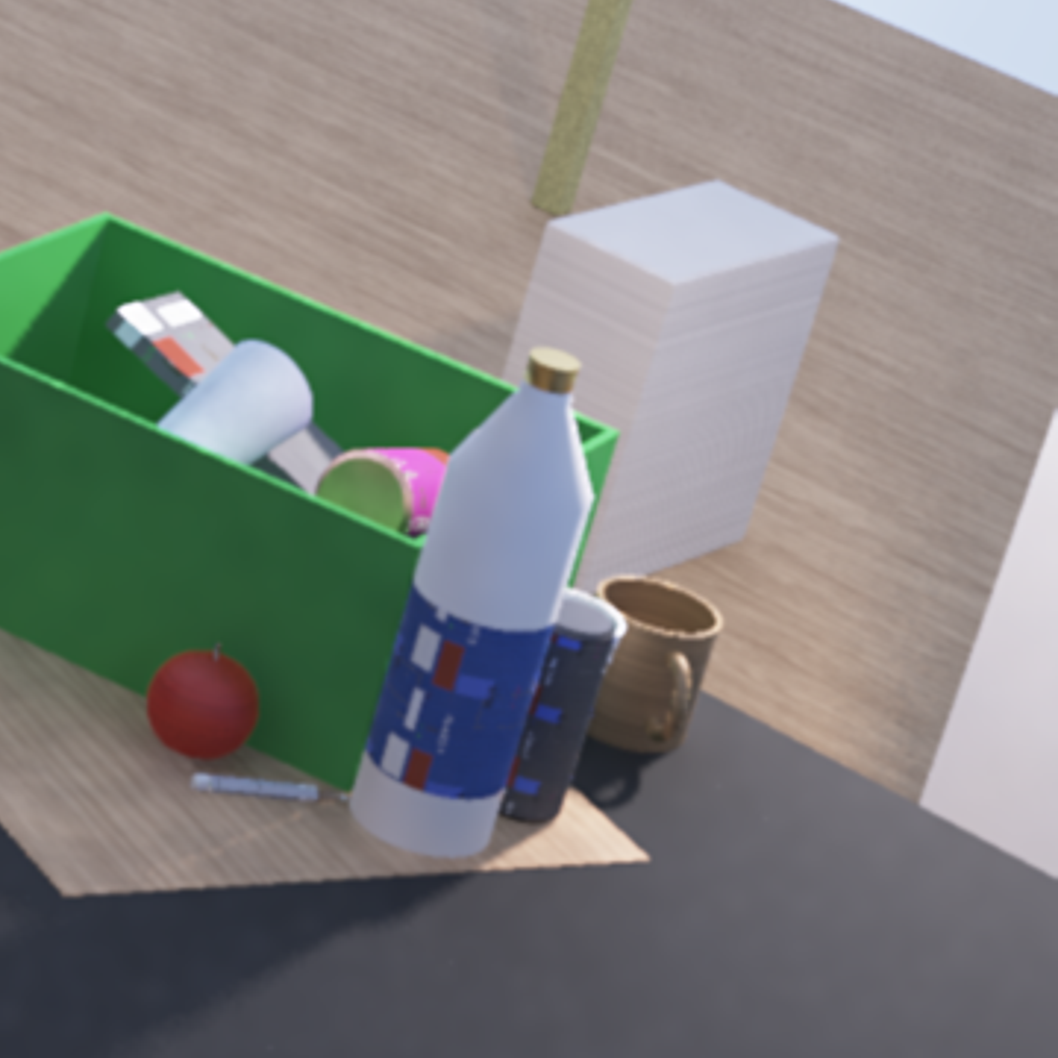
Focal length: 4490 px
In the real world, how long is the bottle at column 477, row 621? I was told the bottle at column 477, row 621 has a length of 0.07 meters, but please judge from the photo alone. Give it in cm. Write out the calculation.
Depth ~ 265.4 cm
Edge pixels: (408, 850), (558, 352)
Size in the image = sqrt((558 - 408)**2 + (850 - 352)**2) = 520 px
Actual size = depth * size in the image / focal length = 265.4 * 520 / 4490 = 30.7 cm
